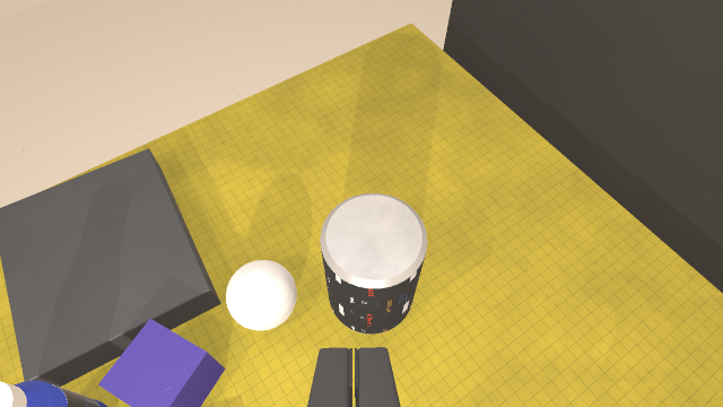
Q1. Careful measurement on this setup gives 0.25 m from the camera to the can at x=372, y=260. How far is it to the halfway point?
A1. It works out to 0.125 m.

